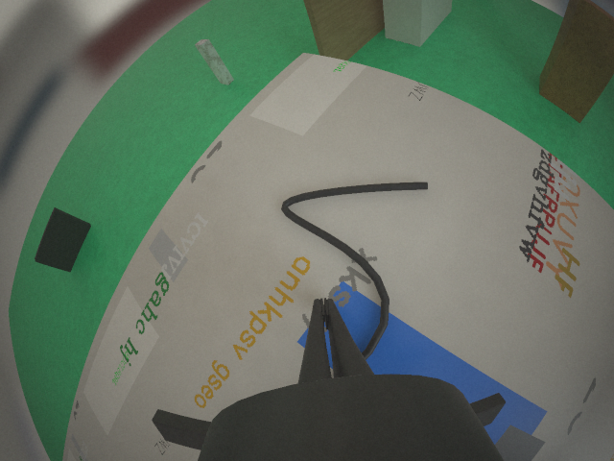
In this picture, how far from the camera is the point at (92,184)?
159.7 cm
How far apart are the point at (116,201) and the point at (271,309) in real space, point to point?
182.2 cm
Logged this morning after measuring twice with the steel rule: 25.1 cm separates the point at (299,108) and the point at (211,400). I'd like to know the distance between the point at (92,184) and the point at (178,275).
236 cm
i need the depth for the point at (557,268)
10.7 cm
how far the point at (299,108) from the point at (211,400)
25.1 cm
